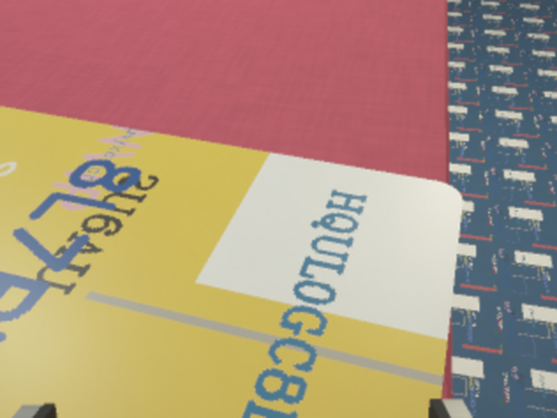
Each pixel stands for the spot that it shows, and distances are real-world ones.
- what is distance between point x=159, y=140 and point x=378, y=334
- Approximately 5 in.
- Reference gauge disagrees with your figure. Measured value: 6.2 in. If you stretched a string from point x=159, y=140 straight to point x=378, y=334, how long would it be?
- From what you told me, 6.2 in.
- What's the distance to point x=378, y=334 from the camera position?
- The depth is 7.3 in.
